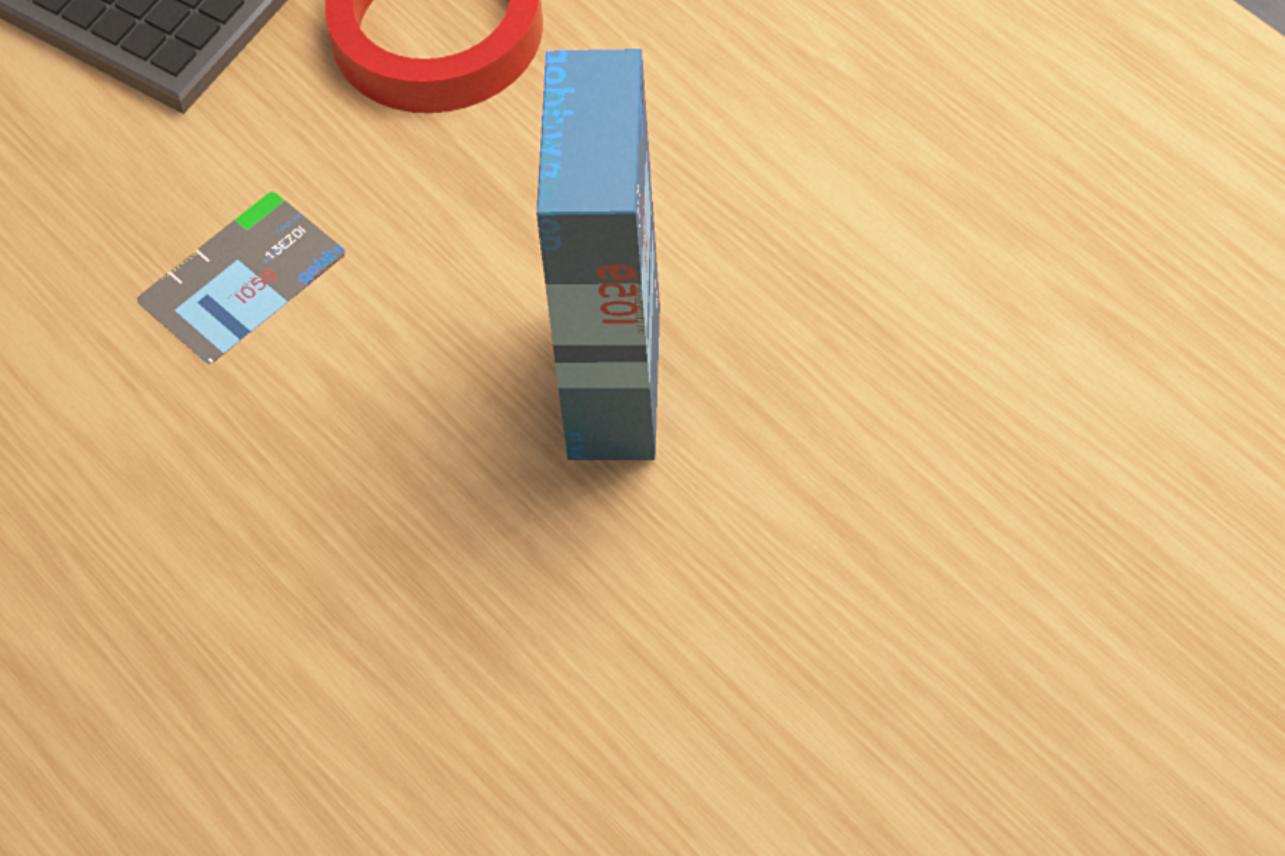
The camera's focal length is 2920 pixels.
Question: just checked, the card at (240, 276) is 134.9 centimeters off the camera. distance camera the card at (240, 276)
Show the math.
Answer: Depth = 134.9 cm, as given
Answer: 134.9 cm
